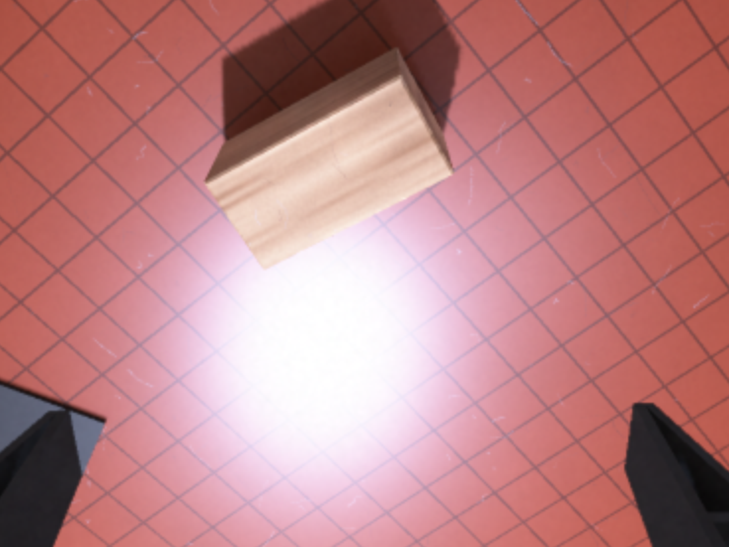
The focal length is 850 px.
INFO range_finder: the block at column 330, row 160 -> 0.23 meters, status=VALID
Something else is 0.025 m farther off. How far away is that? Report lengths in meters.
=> 0.255 m
